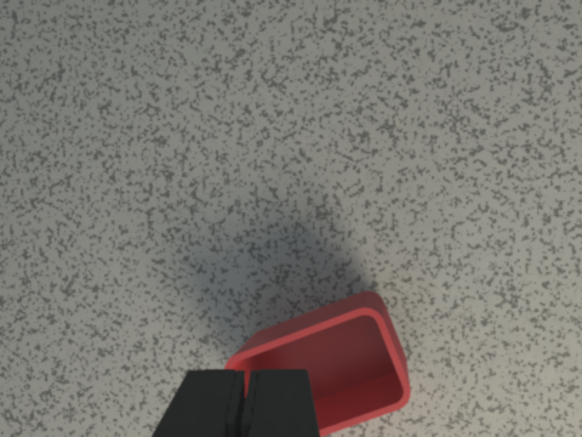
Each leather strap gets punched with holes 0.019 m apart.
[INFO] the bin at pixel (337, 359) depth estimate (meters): 0.372
